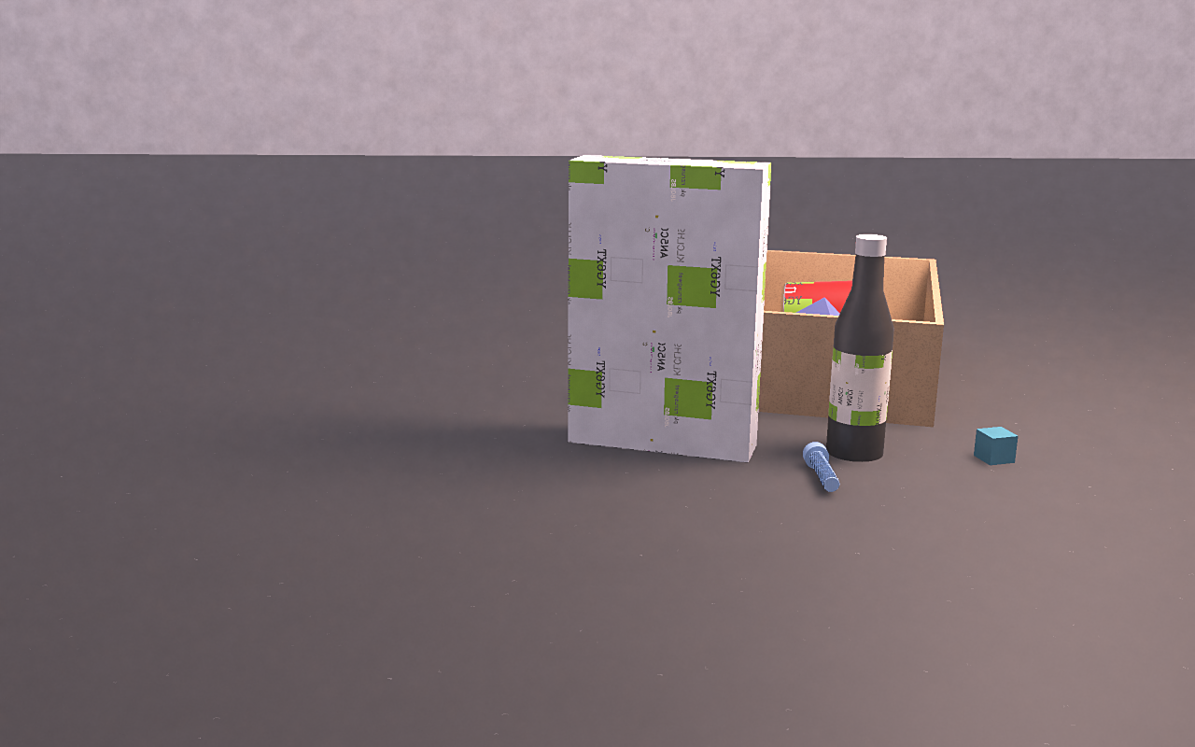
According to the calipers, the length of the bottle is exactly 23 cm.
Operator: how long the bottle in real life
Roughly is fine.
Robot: 23 cm
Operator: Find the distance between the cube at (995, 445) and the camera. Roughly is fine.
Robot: 116 cm
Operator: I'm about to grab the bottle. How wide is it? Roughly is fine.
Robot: 6 cm
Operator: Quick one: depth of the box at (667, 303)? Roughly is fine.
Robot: 114 cm
